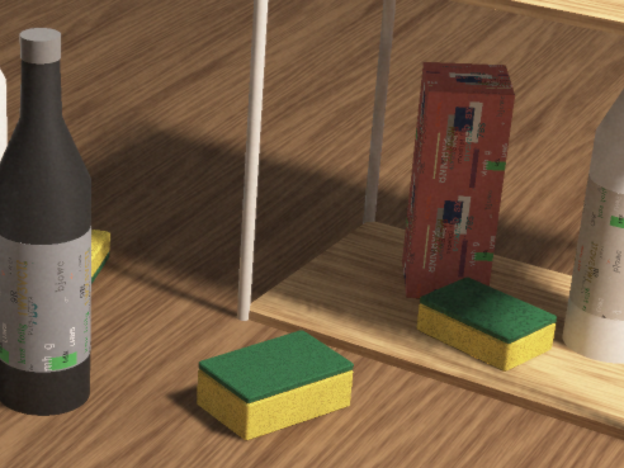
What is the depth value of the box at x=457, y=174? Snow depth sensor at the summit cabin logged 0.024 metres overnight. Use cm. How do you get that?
True size ≈ 19.1 cm
Opposite edges: (447, 285), (470, 64)
Apparent size = √((470 - 447)² + (285 - 64)²) = 222 px
Focal length ≈ 1750 px
Distance from the camera = focal length · true size / apparent size = 1750 · 19.1 / 222 = 150.6 cm
